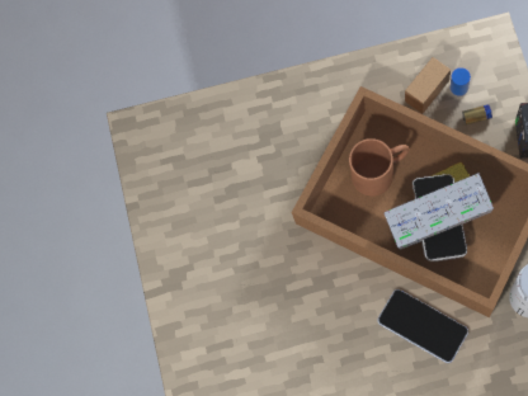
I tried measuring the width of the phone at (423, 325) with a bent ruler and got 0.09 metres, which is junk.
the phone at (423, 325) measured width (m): 0.07
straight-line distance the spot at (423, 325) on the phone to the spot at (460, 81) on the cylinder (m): 0.44
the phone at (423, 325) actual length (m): 0.15
